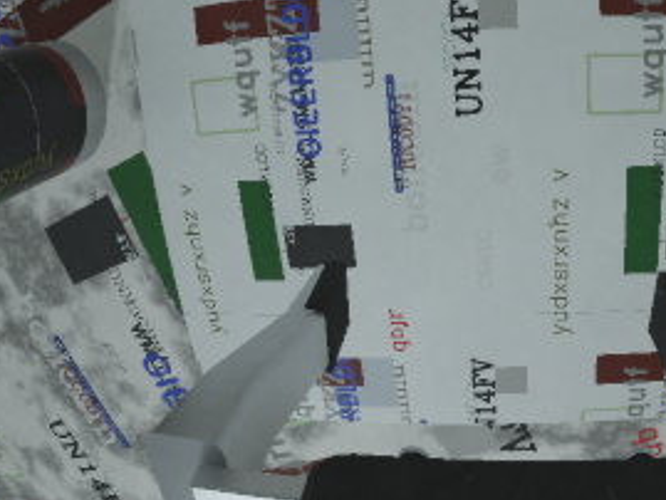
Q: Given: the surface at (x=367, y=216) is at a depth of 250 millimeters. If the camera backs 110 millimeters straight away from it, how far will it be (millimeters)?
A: 360 millimeters
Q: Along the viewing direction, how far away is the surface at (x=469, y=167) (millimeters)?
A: About 231 millimeters
